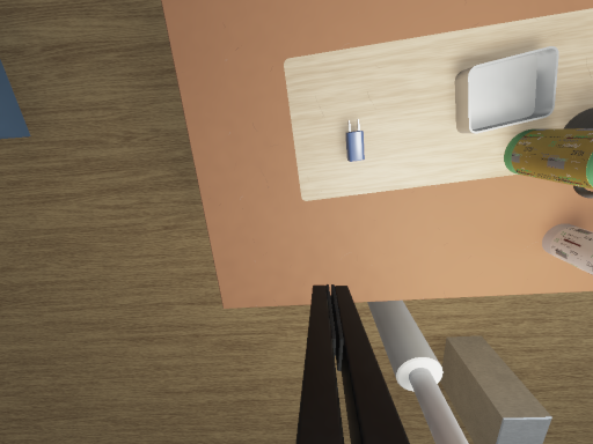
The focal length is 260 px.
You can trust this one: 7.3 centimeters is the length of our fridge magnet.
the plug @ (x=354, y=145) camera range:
36.3 centimeters
